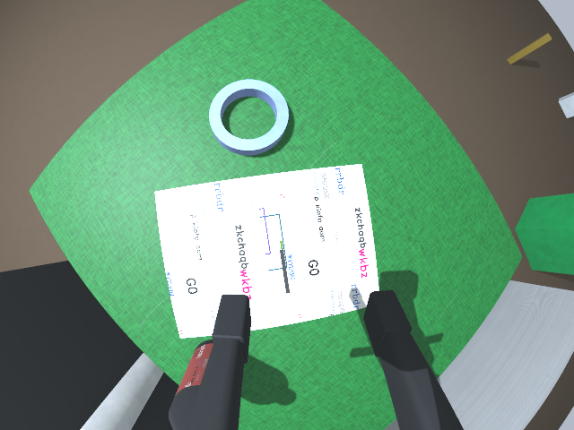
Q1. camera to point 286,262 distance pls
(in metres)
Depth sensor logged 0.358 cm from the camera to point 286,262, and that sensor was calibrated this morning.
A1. About 0.358 m, going by the photo. Is 0.358 cm a typo?

